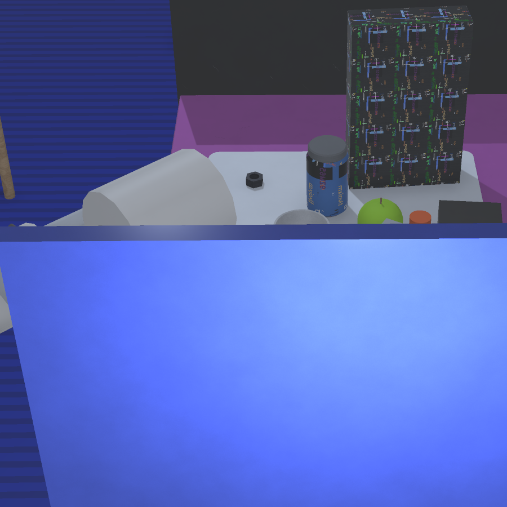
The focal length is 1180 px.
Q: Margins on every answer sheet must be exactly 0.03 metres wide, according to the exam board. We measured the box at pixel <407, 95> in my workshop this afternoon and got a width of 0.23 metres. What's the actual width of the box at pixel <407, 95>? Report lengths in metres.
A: 0.23 metres
